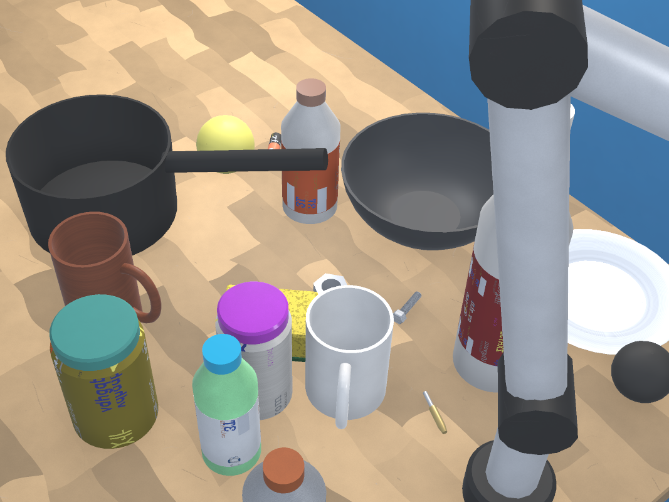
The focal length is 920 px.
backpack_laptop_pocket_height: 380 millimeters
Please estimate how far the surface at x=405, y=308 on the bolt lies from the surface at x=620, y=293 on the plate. Estimated: 224 millimeters.
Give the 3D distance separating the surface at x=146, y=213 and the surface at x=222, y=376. approx 293 millimeters
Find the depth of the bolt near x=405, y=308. I'd say 923 millimeters.
